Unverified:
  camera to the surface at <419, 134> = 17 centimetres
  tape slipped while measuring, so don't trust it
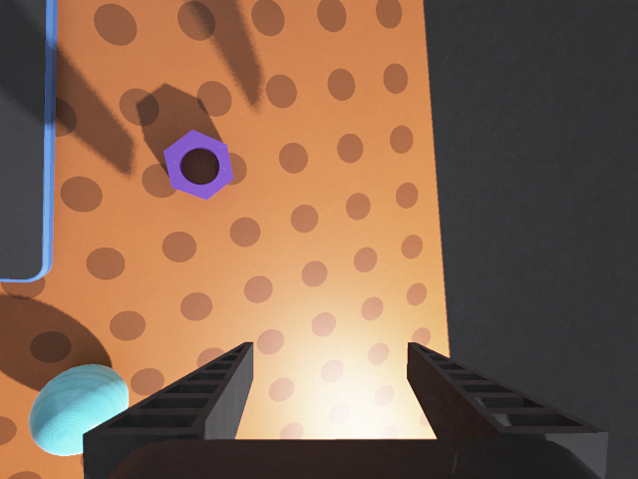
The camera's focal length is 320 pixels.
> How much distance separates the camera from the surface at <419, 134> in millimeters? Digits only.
229
